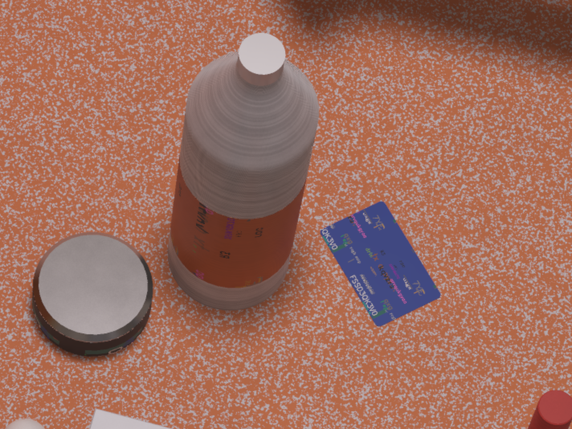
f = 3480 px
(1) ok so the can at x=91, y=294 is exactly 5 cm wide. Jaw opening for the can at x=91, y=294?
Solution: According to the information above, 5 cm.
